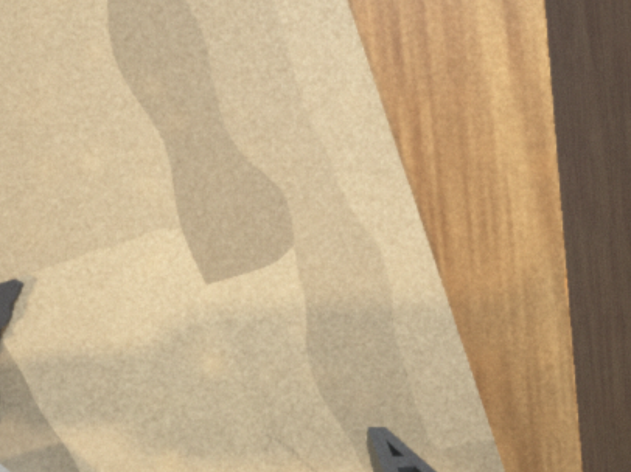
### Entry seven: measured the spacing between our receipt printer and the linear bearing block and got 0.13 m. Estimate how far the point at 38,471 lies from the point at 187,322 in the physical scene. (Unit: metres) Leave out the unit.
0.052

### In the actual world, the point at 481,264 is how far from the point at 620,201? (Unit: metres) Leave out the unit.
0.568

